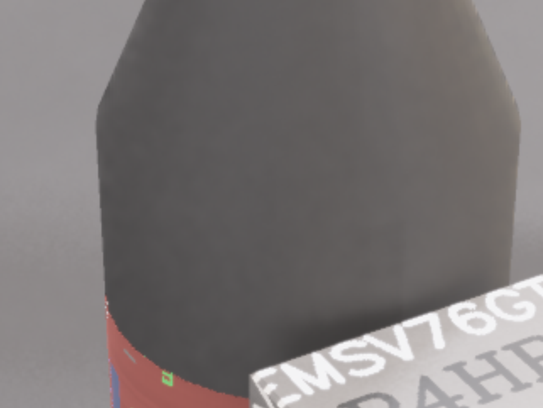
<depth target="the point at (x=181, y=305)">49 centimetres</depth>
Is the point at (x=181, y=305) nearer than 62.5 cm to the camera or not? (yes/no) yes
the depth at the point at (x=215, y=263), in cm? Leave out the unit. 47.8
